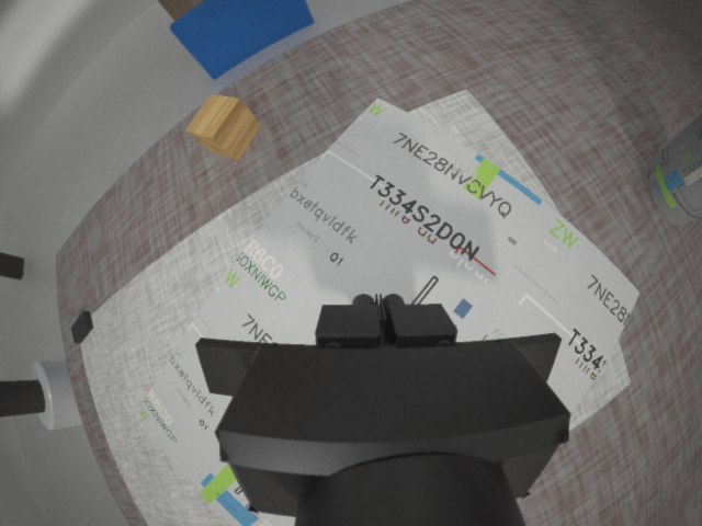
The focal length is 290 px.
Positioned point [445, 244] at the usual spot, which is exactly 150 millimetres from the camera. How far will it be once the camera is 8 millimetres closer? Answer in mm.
That would be 142 millimetres.
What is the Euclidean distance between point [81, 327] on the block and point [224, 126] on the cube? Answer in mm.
236 millimetres
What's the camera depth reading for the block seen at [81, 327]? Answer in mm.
It's 193 millimetres away.
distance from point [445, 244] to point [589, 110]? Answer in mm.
I get 163 millimetres.
